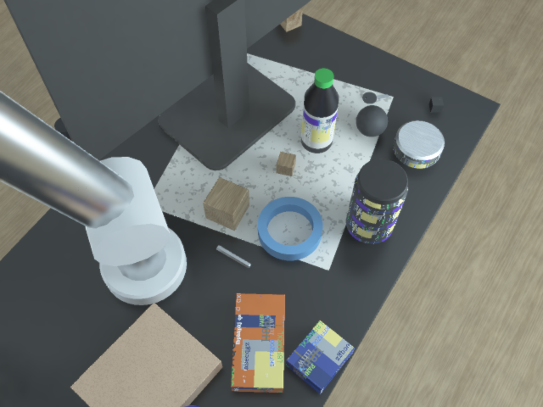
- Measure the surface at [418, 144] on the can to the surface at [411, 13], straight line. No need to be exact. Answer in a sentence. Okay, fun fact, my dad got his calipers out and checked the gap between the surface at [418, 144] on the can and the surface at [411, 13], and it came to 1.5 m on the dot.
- Measured point to point, the surface at [418, 144] on the can and the surface at [411, 13] are 1.5 m apart.
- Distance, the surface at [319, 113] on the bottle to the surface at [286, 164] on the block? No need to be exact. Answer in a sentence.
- A straight line from the surface at [319, 113] on the bottle to the surface at [286, 164] on the block would be 0.11 m long.
